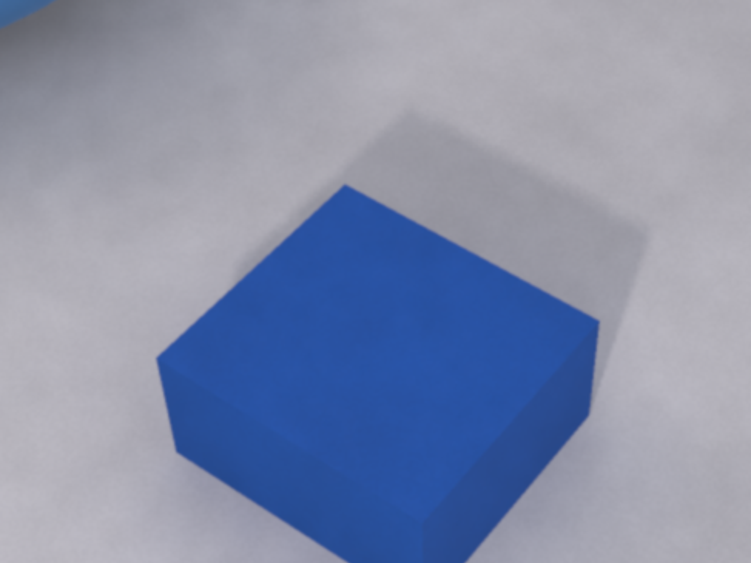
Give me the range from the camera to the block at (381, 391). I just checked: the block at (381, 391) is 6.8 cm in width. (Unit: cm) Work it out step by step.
Physical size = 6.8 cm (as stated)
Edges: (233, 287), (533, 480)
Apparent size = sqrt((533 - 233)^2 + (480 - 287)^2) = 357 px
Focal length: about 1650 px
Depth = focal length * physical size / apparent size = 1650 * 6.8 / 357 = 31.4 cm
